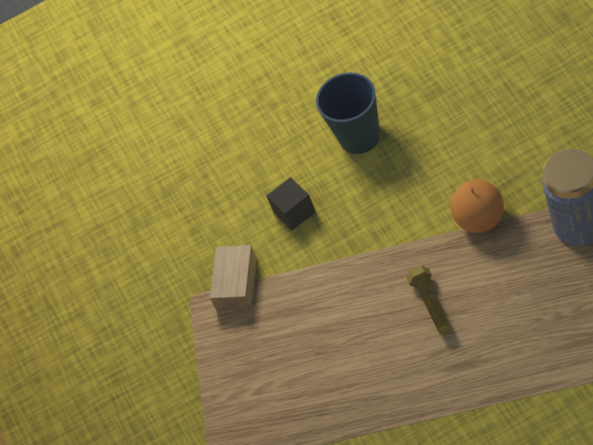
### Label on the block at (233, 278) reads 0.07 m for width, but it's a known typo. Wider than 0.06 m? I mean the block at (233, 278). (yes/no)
no

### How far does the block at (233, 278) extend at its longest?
0.08 m

